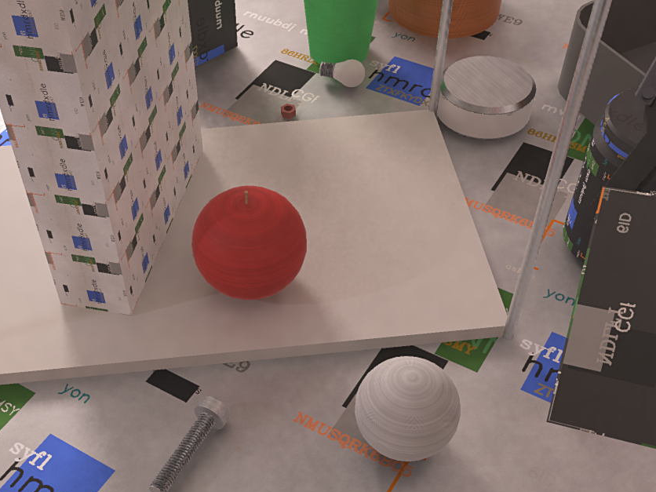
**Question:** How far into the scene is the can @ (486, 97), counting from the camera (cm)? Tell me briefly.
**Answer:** Maybe 77.1 centimeters.

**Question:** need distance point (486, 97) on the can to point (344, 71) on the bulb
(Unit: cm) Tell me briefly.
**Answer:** Approximately 13.7 centimeters.

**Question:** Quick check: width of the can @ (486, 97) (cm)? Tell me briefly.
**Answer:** Somewhere near 7.9 centimeters.

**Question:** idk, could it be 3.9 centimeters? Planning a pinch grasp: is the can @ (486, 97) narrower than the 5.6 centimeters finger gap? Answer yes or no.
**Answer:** no

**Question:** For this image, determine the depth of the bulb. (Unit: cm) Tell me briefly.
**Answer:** It's 82.8 centimeters away.

